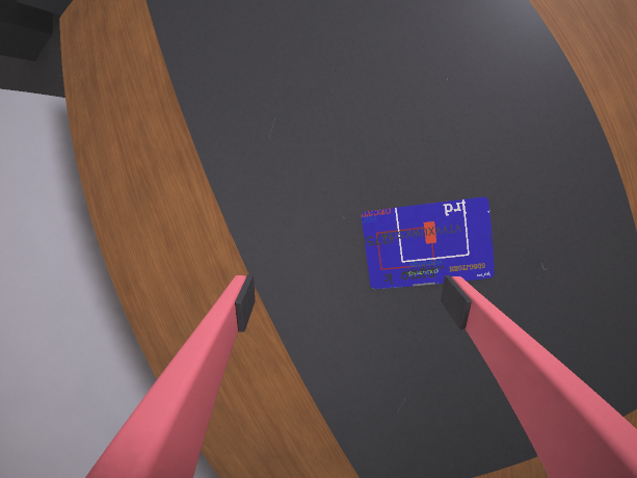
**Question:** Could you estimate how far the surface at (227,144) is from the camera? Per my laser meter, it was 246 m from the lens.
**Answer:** Roughly 246 millimeters. The 246 m figure must have the wrong number or unit.

